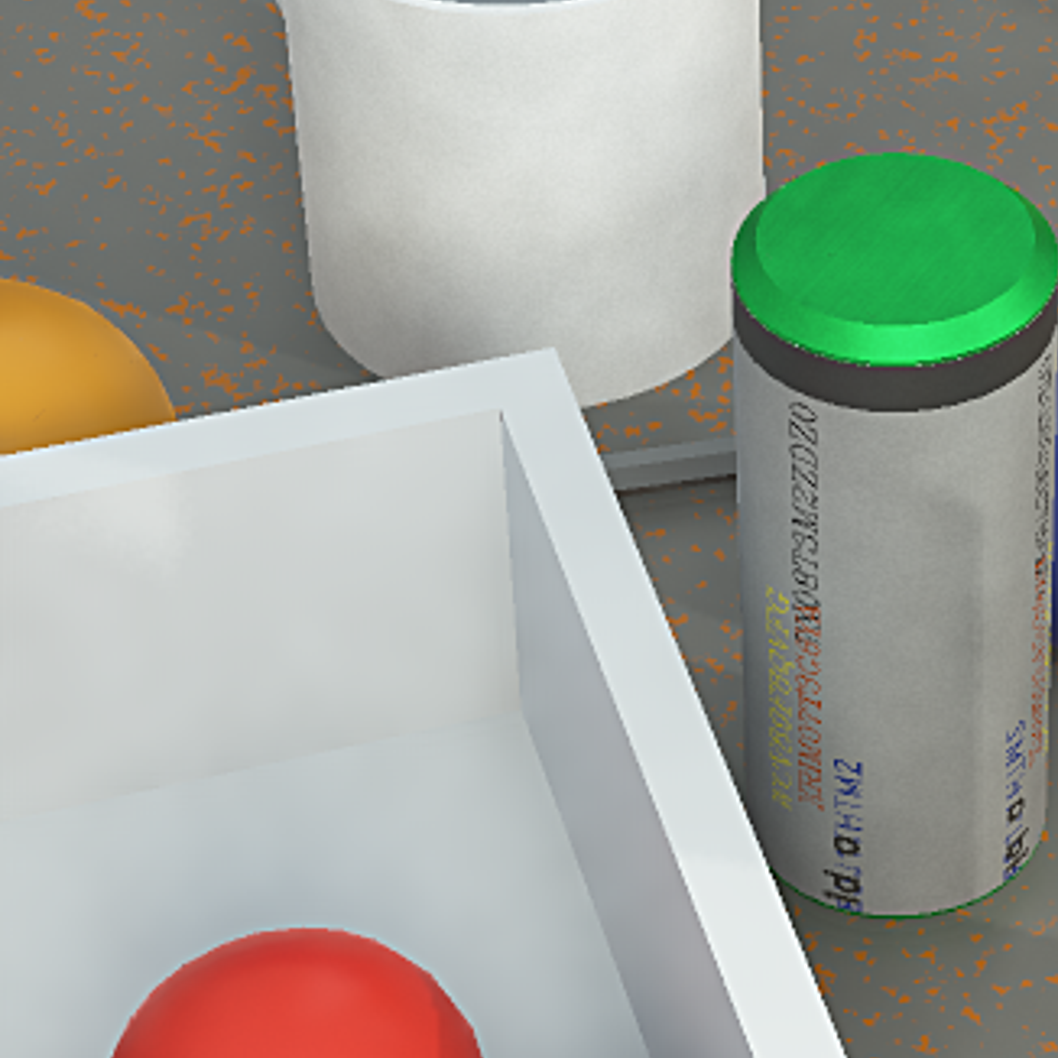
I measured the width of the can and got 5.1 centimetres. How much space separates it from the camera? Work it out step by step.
True size = 5.1 cm (from the question)
Opposite edges: (741, 535), (1049, 535)
Size in the image = 1049 - 741 = 308 px
Focal length: about 4870 px
Distance from the camera = focal length * true size / size in the image = 4870 * 5.1 / 308 = 80.6 cm
